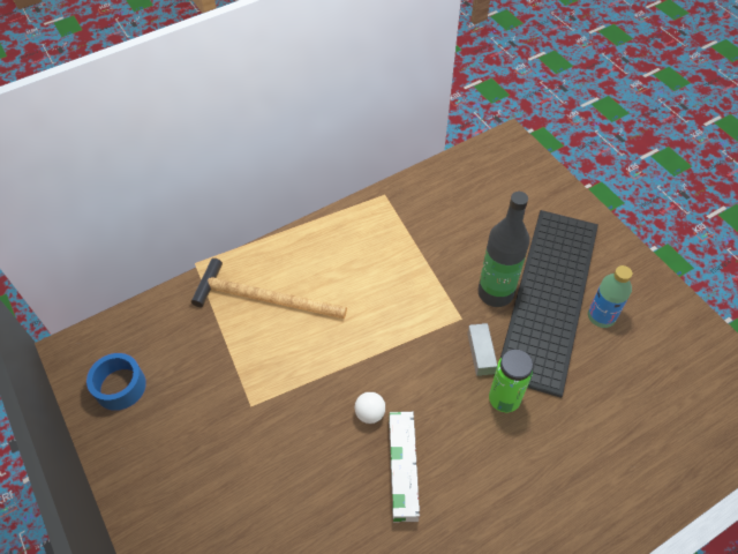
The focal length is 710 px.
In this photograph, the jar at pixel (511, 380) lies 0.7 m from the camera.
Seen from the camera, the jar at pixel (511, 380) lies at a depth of 0.7 m.
